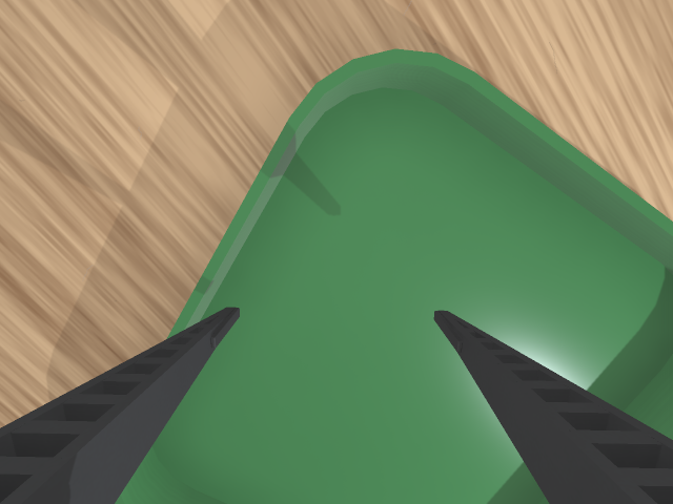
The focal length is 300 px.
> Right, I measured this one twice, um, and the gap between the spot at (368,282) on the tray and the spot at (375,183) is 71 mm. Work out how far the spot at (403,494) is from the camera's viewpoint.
260 mm
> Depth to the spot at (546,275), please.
221 mm
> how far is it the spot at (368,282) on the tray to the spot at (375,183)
71 mm
